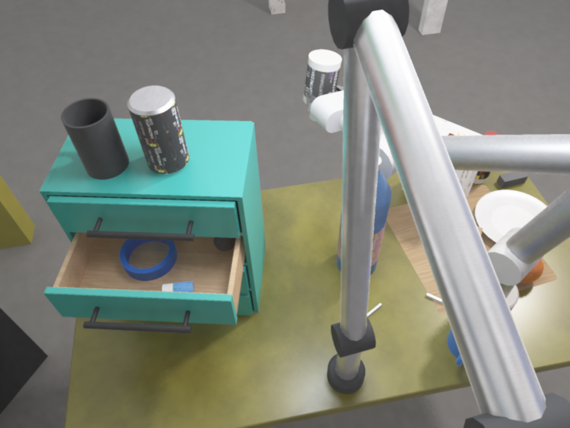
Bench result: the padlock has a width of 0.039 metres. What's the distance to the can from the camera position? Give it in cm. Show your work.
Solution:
True size ≈ 6.3 cm
Edge pixels: (138, 137), (180, 123)
Apparent size = √((180 − 138)² + (137 − 123)²) = 44 px
Focal length ≈ 480 px
Depth = focal length × true size ÷ apparent size = 480 × 6.3 ÷ 44 = 68.7 cm
